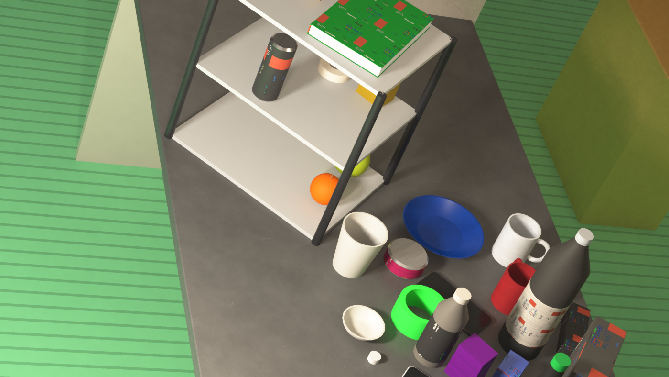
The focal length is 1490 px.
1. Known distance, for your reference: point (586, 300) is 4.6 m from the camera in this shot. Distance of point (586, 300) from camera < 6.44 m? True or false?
true
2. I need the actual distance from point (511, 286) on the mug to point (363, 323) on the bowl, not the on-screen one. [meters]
0.36
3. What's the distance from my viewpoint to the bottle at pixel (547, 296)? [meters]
3.18
